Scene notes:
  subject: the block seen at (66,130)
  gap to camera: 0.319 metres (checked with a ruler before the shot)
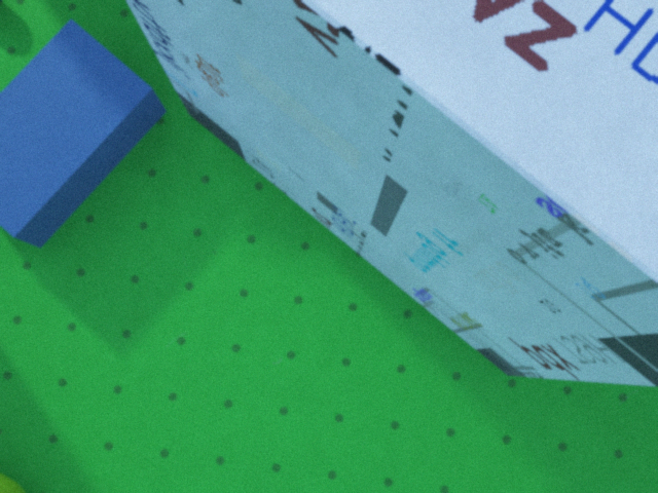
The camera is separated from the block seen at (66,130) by 0.319 metres.
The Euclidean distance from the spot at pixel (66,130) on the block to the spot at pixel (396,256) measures 0.134 metres.
